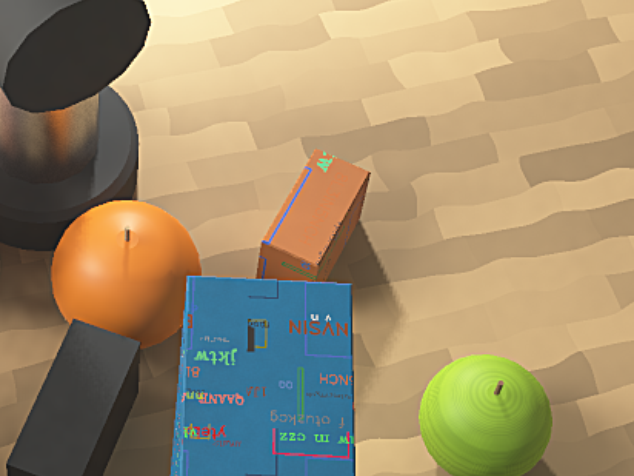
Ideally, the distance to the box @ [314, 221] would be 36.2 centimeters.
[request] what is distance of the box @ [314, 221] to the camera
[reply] 85 centimeters
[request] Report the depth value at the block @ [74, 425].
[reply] 77.1 centimeters
